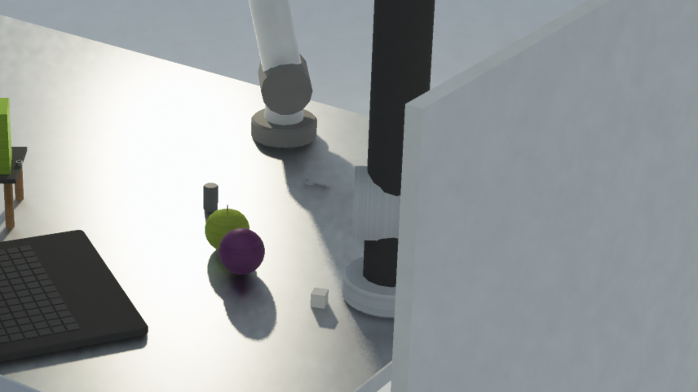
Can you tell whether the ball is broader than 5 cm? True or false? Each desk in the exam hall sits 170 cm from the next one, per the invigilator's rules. True.
